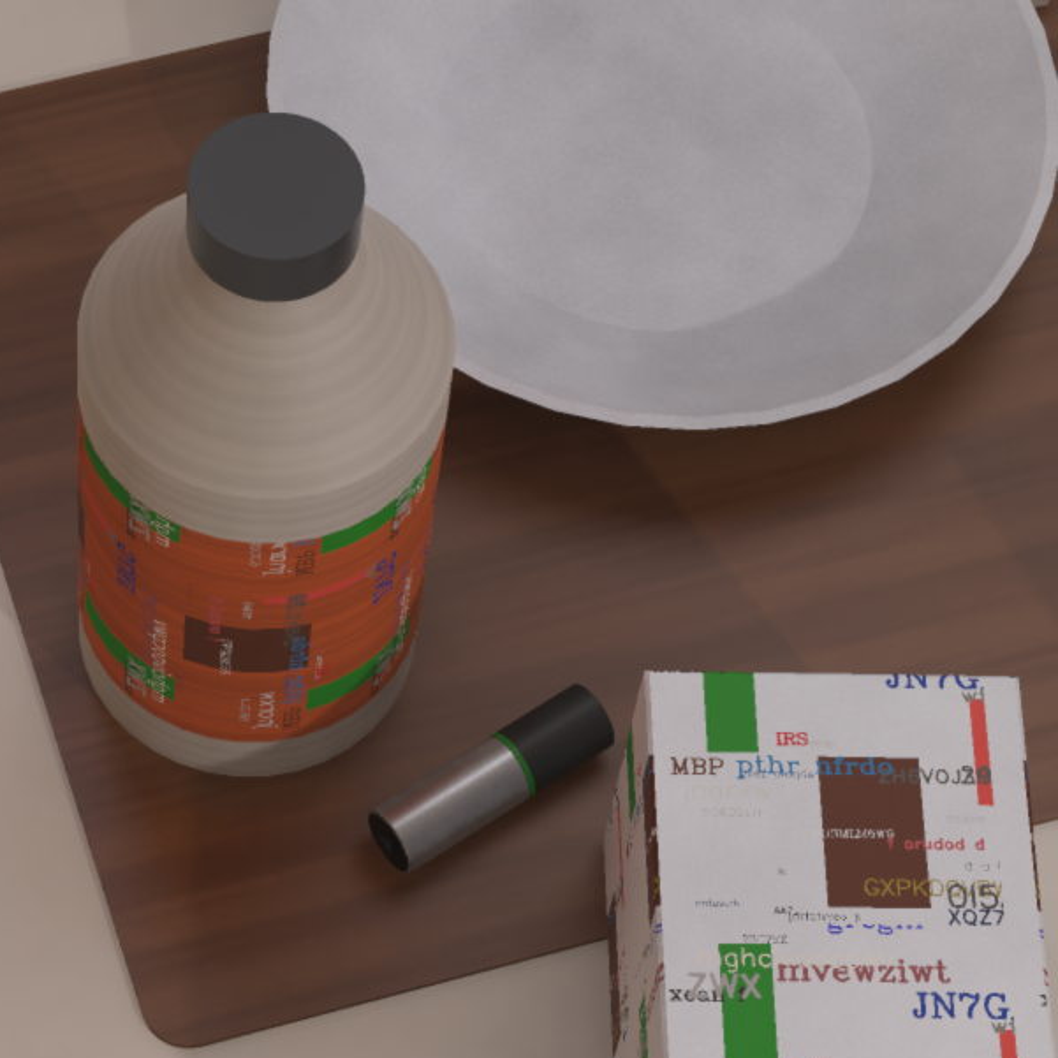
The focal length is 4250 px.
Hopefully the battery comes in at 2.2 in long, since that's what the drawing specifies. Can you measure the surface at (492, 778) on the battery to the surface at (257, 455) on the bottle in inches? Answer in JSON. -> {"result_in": 4.4}
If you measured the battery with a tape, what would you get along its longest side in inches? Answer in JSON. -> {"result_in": 2.1}
